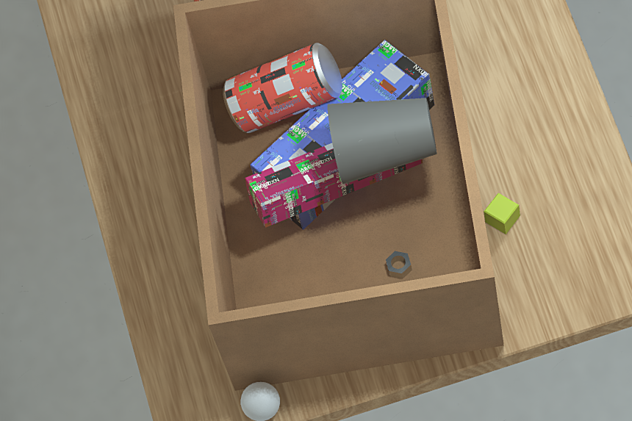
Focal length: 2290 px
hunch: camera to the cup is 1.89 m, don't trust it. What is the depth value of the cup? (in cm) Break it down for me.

Physical span ≈ 7.3 cm
Endpoints: (375, 102), (389, 169)
Span in the image = √((389 − 375)² + (169 − 102)²) = 68 px
Distance from the camera = focal length × physical span / span in the image = 2290 × 7.3 / 68 = 245.8 cm
